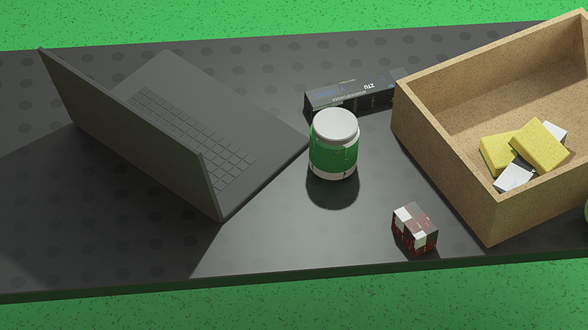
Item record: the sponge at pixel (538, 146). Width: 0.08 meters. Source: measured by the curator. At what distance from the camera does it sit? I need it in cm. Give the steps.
Physical size ≈ 8.0 cm (given)
Opposite edges: (525, 159), (552, 135)
Size in the image = sqrt((552 - 525)^2 + (159 - 135)^2) = 36 px
Focal length ≈ 1270 px
Depth = focal length * physical size / size in the image = 1270 * 8.0 / 36 = 282.2 cm
